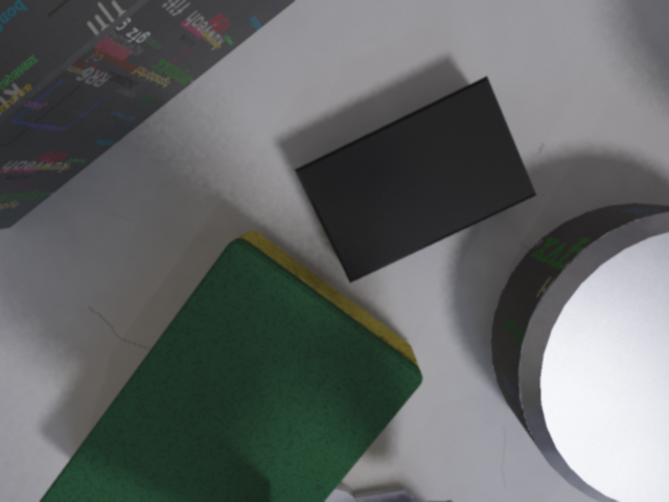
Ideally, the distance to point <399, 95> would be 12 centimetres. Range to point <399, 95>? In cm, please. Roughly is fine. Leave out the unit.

15

